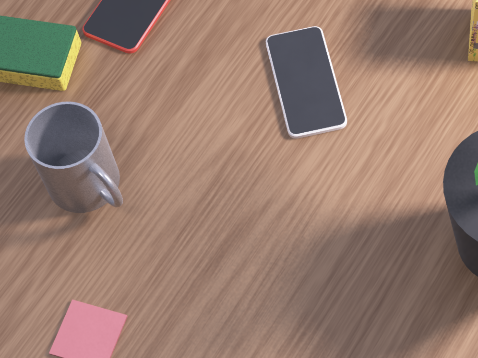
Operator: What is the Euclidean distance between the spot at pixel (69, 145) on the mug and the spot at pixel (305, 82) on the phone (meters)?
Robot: 0.28
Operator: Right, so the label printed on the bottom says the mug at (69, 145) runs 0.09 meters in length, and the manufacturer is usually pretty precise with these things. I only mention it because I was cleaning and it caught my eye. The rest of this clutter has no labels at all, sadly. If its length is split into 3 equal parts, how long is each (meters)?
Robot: 0.03
